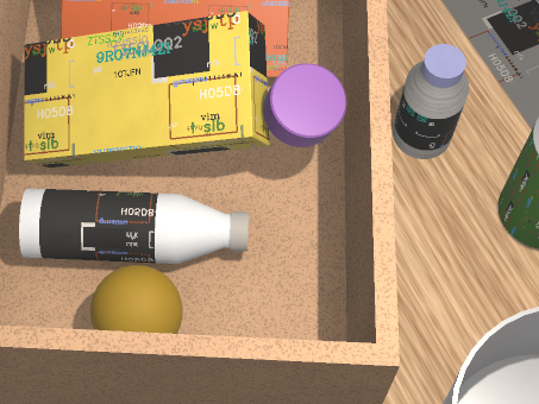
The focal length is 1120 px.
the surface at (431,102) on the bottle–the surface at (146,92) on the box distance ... 8.3in.
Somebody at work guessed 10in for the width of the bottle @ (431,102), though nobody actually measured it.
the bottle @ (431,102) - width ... 1.8in.
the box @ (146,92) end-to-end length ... 7.6in.
